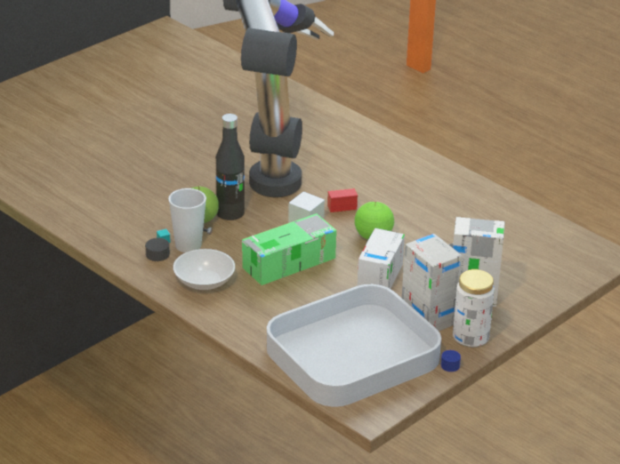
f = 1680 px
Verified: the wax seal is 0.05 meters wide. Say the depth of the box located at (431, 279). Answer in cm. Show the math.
True size ≈ 10.7 cm
Edges: (403, 280), (457, 284)
Size in the image = √((457 − 403)² + (284 − 280)²) = 54 px
Depth = focal length × true size ÷ size in the image = 1680 × 10.7 ÷ 54 = 332.9 cm
